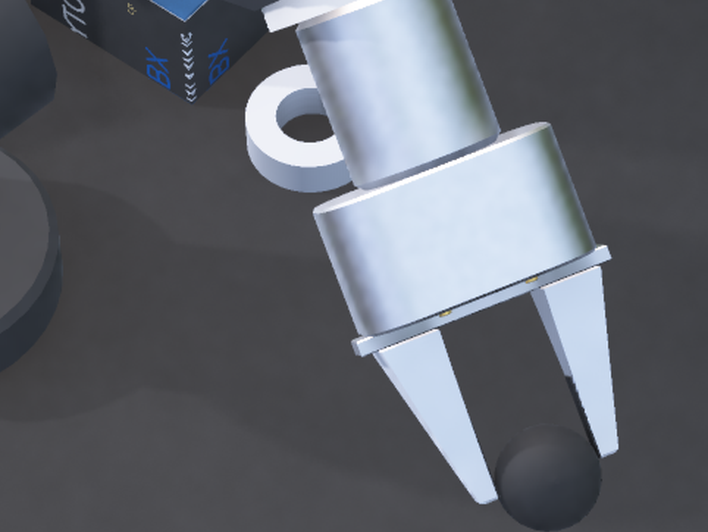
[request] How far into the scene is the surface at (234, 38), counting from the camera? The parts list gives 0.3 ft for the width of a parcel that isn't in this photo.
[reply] 7.2 ft
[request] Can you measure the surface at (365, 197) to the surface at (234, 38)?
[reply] 1.6 ft
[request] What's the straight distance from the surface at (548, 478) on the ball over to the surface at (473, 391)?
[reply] 1.2 ft
